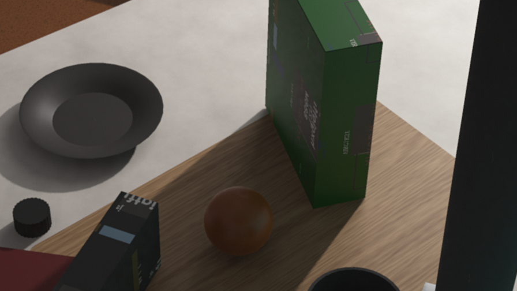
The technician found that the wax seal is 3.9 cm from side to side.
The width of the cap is 4 cm.
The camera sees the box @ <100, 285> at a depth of 109 cm.
